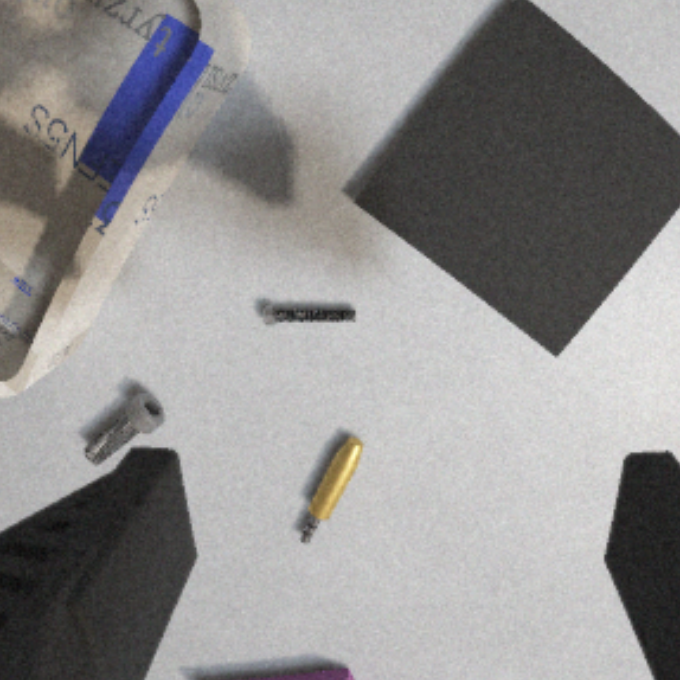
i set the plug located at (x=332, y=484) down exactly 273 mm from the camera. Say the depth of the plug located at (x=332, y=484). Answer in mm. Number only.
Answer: 273
